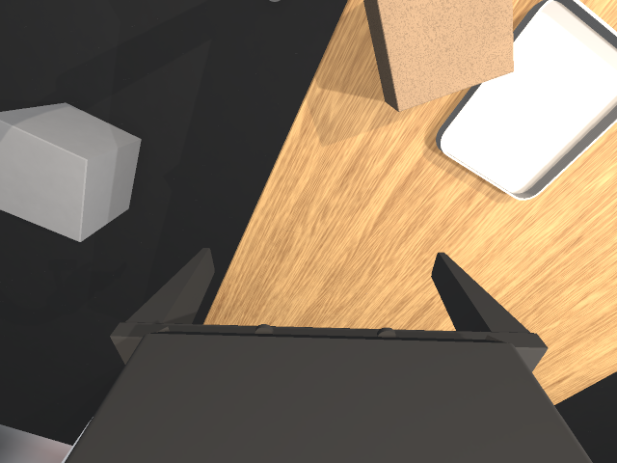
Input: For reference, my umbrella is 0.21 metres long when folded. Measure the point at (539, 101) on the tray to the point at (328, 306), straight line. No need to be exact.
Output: 0.45 metres
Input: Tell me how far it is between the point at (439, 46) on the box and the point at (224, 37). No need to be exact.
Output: 1.09 metres
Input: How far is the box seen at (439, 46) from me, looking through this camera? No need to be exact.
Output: 0.27 metres
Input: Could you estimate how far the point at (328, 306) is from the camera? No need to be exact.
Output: 0.57 metres
